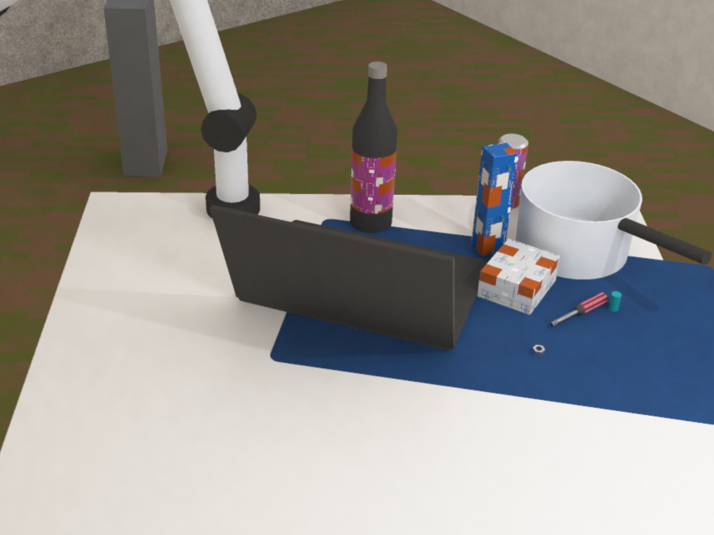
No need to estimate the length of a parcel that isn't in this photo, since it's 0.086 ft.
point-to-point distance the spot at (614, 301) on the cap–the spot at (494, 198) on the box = 0.8 ft
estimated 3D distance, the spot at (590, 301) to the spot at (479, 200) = 0.8 ft
